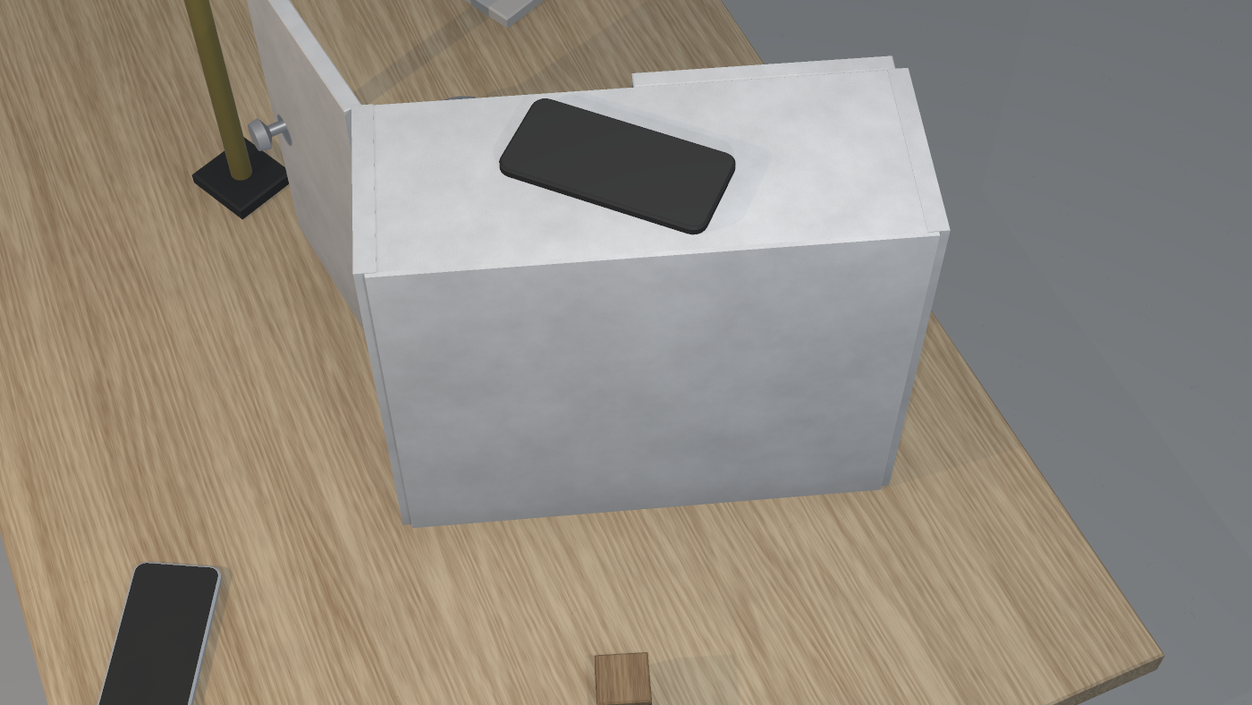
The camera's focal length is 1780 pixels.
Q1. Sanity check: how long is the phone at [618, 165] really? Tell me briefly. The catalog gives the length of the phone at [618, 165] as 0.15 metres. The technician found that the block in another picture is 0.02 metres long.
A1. 0.15 metres, going by the figure you gave.

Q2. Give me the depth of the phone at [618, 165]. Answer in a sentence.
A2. That's 1.2 metres.

